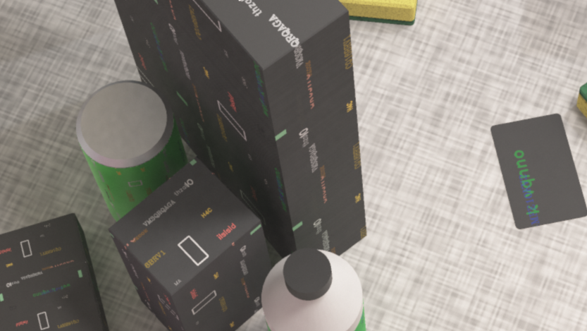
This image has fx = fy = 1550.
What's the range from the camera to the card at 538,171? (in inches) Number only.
44.6

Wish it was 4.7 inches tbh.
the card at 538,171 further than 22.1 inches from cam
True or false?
true

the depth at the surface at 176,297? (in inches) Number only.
38.6

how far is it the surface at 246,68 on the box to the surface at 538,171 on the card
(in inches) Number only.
13.8

